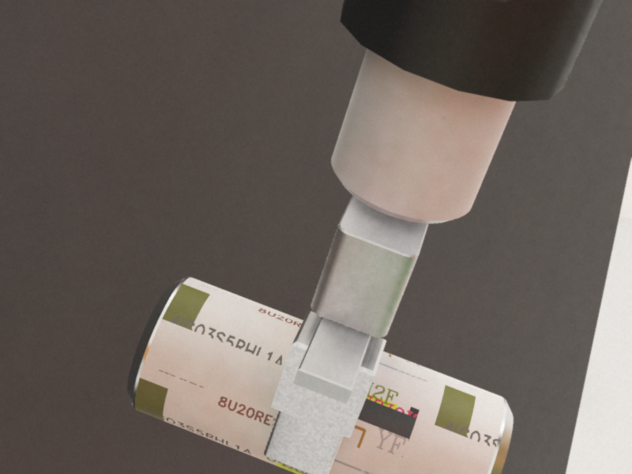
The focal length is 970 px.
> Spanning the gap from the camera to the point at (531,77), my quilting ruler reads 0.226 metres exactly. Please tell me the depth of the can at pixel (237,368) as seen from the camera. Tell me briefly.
It's 0.293 metres away.
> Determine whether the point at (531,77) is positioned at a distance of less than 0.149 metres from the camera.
nope
